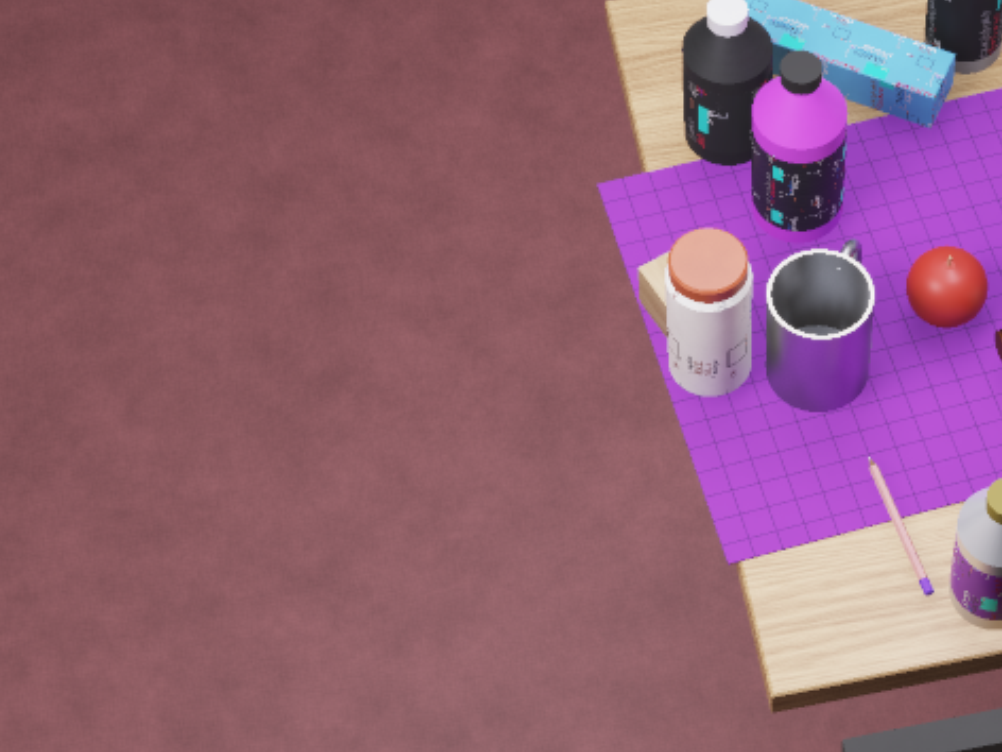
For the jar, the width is 0.06m.
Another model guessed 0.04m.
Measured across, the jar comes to 0.06m.
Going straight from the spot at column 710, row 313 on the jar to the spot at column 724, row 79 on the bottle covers 0.21m.
